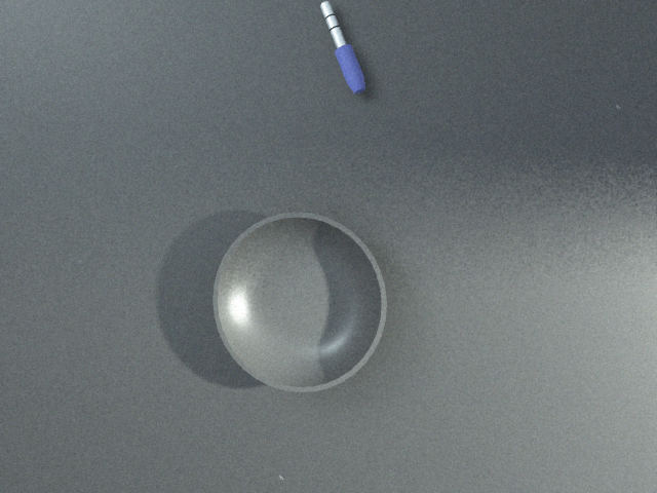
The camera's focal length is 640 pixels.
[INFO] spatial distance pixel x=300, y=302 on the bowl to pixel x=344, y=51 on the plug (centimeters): 15.1
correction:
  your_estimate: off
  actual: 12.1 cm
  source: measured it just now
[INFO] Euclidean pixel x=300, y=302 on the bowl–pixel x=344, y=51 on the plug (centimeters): 12.1
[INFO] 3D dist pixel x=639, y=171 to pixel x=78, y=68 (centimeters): 28.3
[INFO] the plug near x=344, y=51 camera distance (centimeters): 30.1
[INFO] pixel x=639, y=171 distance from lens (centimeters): 28.1
